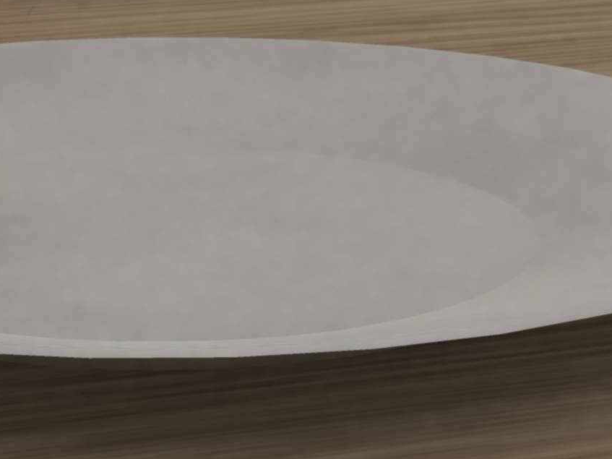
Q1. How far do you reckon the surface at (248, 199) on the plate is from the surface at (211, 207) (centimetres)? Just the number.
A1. 1

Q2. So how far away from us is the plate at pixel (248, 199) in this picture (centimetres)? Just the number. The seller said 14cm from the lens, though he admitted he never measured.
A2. 58.1

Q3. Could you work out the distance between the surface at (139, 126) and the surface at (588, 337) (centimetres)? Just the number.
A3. 16.1

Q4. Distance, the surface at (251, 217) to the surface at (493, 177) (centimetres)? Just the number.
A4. 5.7

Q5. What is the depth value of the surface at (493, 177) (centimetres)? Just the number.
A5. 59.4

